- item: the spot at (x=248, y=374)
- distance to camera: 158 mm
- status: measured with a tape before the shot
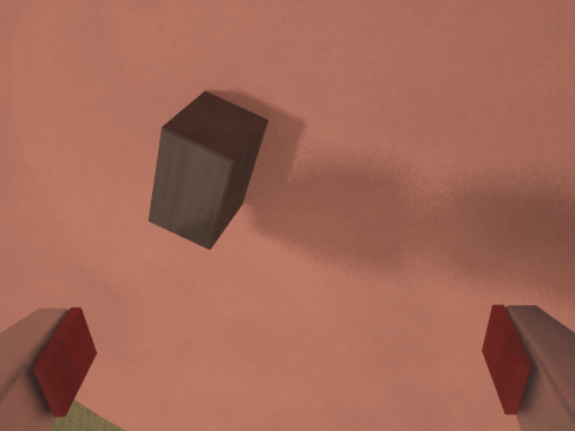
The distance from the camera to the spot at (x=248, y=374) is 158 mm.
